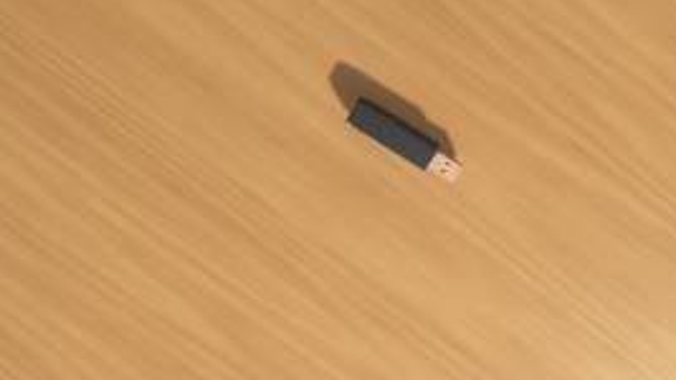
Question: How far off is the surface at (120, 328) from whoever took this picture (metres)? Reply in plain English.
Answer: The camera sees the surface at (120, 328) at a depth of 0.4 meters.

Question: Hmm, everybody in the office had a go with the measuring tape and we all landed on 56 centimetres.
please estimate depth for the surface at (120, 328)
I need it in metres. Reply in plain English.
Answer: The z-distance from the camera to the surface at (120, 328) is 0.56 meters.

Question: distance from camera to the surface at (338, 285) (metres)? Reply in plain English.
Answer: The range from the camera to the surface at (338, 285) is 0.53 meters.

